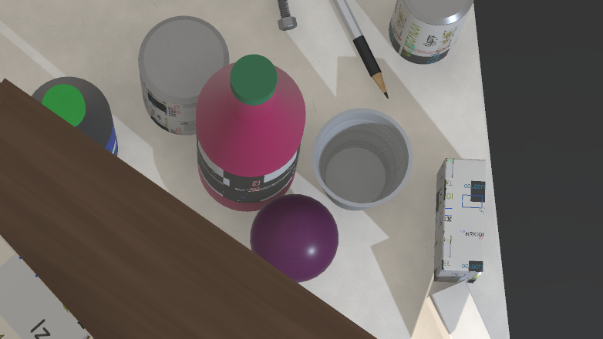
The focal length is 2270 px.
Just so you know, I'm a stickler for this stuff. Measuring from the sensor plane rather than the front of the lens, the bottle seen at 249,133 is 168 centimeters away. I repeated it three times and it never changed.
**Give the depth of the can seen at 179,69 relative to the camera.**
About 180 centimeters.

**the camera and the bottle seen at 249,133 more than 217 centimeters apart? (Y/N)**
N.

